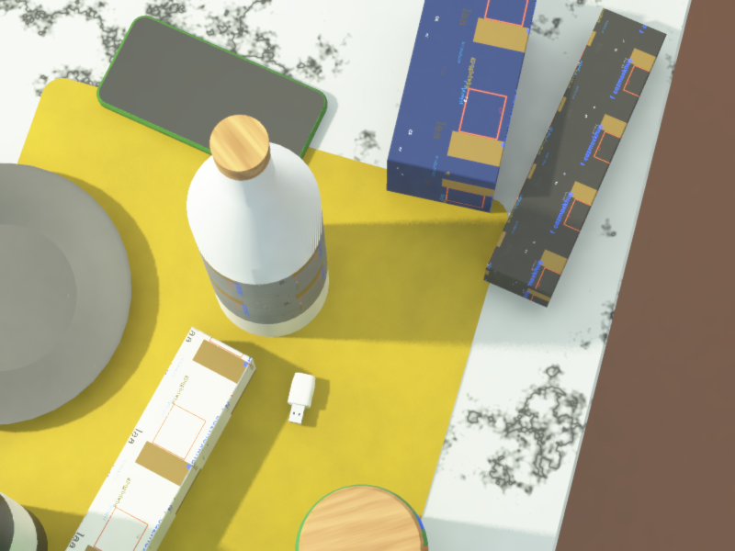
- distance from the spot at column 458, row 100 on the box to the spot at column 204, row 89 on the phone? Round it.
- 18 cm
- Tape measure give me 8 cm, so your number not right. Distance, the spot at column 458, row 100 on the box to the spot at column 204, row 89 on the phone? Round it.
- 8 cm
